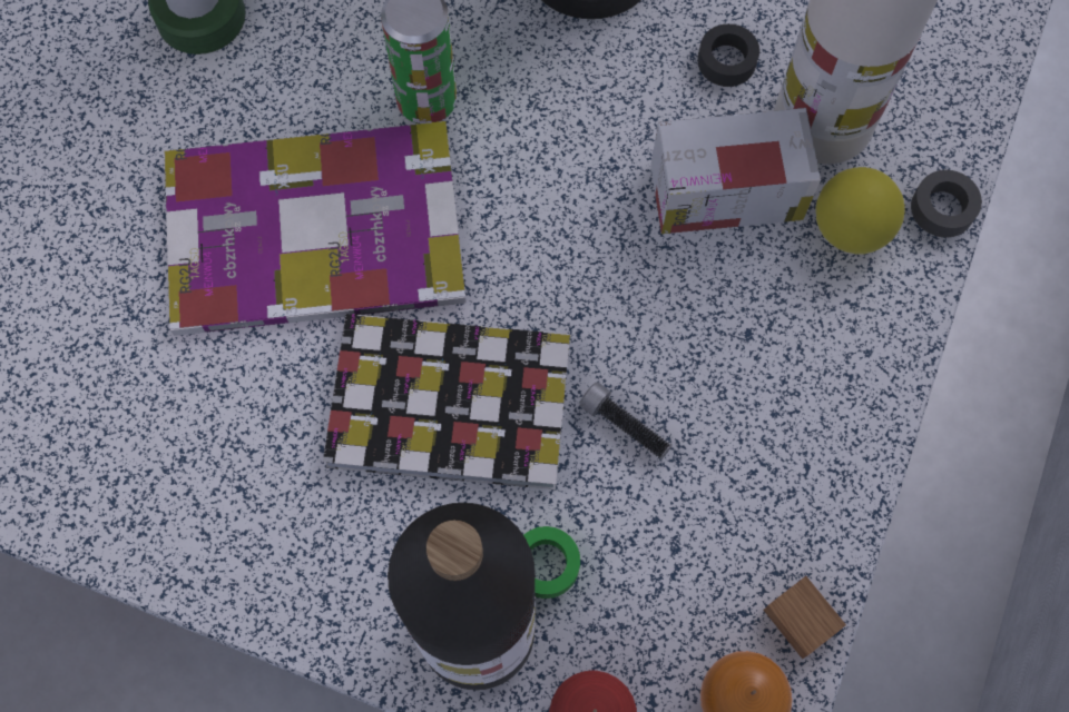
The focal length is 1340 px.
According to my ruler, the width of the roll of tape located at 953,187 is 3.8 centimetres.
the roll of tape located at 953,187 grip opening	3.8 centimetres
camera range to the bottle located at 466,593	53.7 centimetres
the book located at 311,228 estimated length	17.3 centimetres
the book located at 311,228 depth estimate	80.1 centimetres
